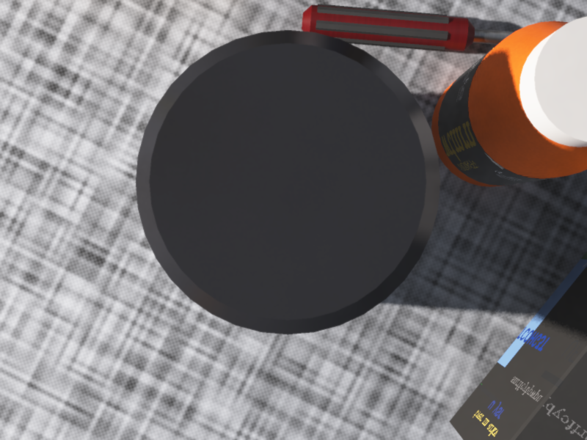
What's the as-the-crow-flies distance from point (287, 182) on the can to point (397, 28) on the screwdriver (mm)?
120 mm
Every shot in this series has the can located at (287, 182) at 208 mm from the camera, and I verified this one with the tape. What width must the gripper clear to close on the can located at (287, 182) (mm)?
74 mm
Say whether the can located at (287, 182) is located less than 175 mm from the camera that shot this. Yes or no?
No
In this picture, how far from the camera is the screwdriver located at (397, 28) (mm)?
306 mm
